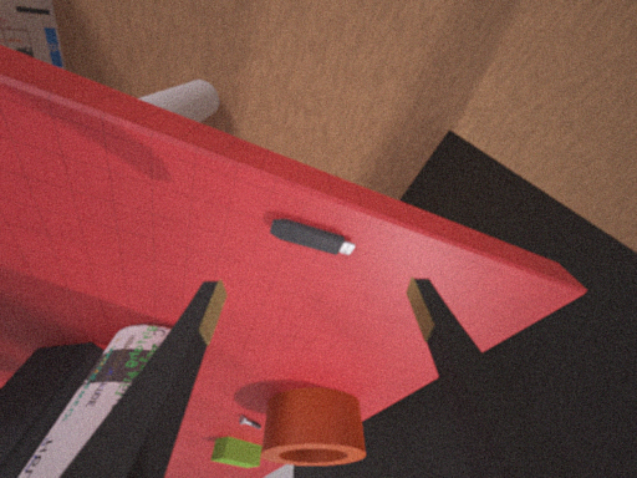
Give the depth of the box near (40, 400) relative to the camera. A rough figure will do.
Roughly 7 inches from the viewpoint.
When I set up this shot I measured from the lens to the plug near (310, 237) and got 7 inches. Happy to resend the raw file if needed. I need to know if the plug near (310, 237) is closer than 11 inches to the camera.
Yes.
